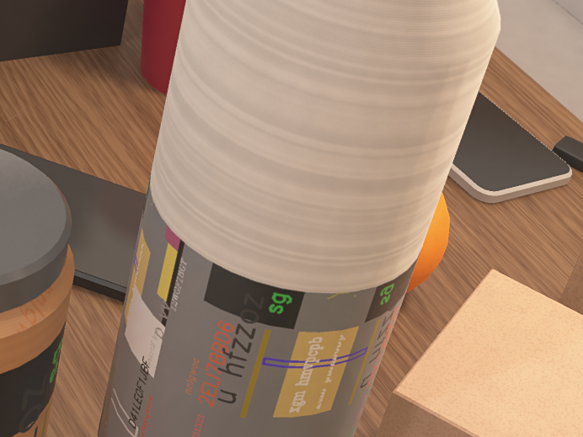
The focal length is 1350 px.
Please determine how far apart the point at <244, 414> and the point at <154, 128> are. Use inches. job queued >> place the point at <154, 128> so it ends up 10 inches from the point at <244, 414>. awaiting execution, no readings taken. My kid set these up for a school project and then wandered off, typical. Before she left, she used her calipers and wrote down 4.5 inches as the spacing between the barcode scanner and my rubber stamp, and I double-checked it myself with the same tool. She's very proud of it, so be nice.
13.2 inches
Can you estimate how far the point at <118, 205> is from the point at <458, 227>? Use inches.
7.3 inches
